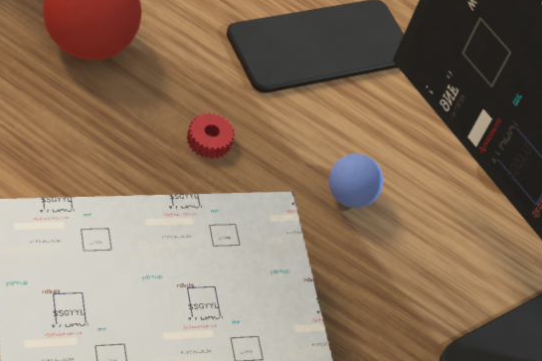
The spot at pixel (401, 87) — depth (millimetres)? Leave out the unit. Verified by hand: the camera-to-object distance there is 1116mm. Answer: 1116
